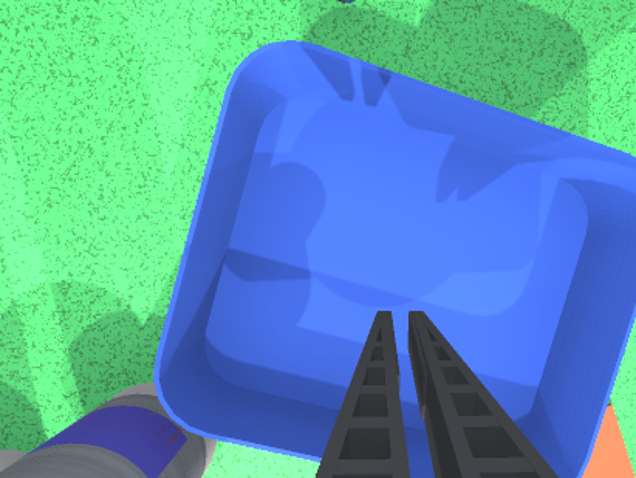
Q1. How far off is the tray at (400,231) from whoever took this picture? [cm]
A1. roughly 18.6 cm

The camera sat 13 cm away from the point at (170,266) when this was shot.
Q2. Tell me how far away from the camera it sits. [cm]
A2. 13 cm

